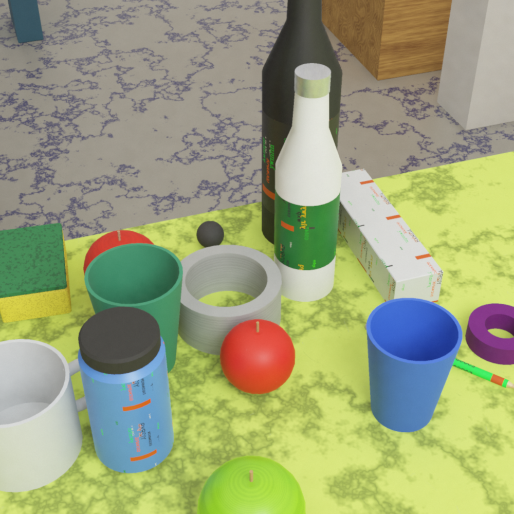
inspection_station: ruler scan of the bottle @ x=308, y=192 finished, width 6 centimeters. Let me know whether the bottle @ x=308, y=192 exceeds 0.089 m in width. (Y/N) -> N
